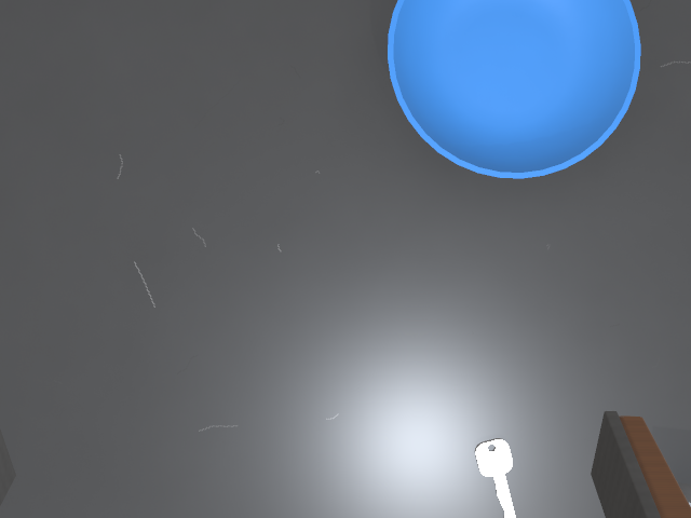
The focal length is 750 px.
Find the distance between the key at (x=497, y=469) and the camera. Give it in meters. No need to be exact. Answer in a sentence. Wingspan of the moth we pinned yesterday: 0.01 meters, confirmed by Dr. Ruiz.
The depth is 0.4 meters.

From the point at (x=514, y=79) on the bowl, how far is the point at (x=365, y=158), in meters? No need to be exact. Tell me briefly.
Around 0.09 meters.

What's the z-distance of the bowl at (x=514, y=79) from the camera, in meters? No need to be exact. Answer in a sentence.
It's about 0.4 meters away.

